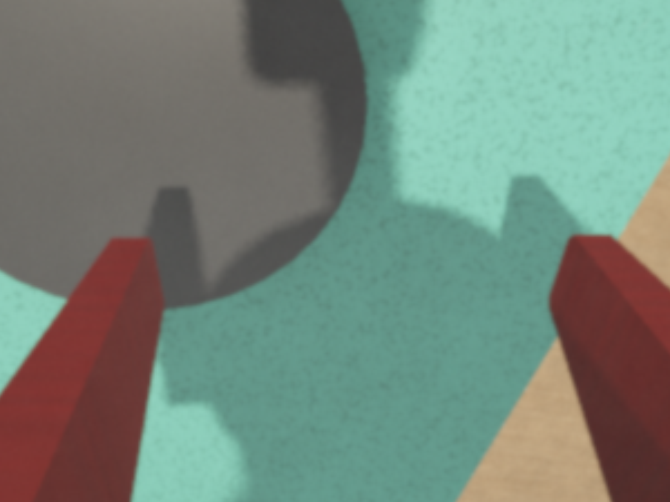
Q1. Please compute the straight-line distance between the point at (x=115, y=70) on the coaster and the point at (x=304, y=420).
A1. around 4.6 in

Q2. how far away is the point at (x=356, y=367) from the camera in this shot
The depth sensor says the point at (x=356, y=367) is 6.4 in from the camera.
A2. 6.4 in

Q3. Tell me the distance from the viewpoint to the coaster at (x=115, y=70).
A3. around 4.3 in

